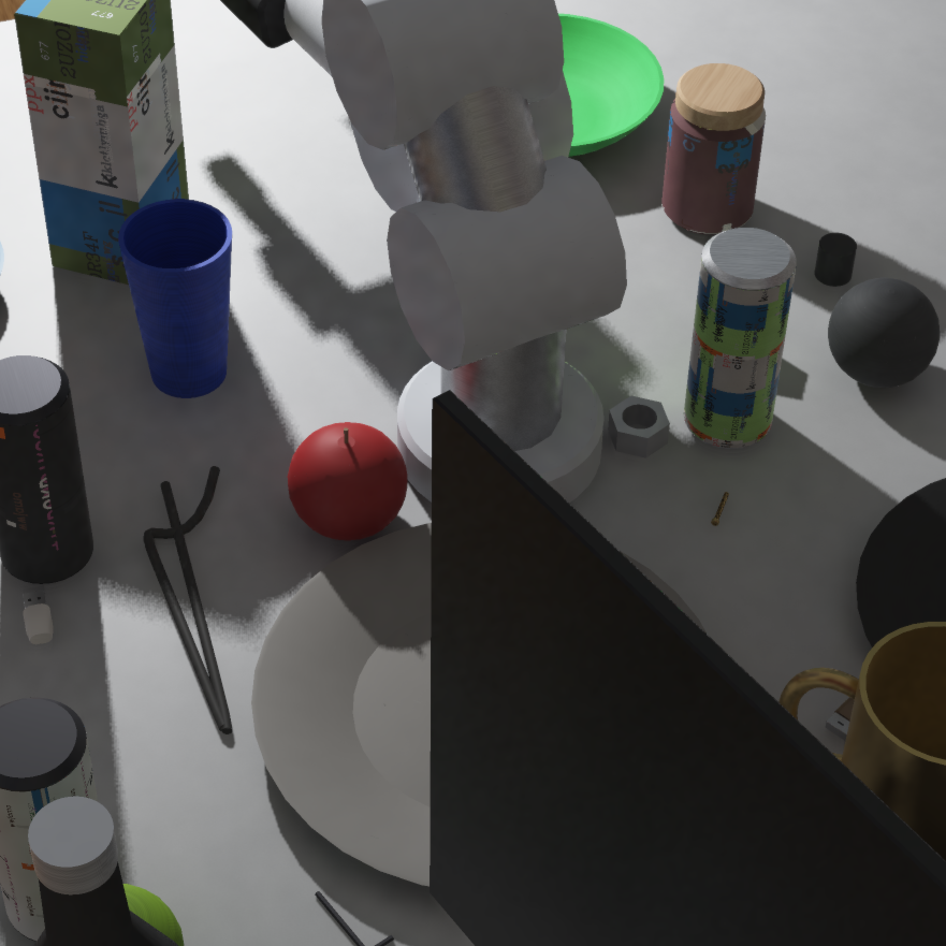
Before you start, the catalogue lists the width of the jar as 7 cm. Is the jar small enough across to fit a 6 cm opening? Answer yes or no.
no
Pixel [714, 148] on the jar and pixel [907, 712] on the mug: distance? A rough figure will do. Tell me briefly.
Straight line: 50 cm.
